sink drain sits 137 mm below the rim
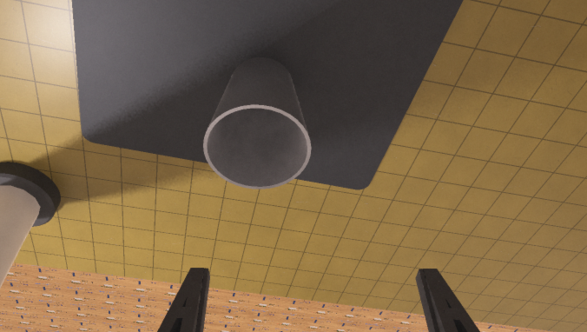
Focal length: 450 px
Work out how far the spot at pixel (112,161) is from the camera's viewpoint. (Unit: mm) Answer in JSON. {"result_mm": 502}
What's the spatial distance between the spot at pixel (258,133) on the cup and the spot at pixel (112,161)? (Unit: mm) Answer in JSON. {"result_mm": 188}
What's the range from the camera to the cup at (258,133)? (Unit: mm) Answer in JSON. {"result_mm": 433}
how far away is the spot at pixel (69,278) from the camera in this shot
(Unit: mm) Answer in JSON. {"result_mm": 2057}
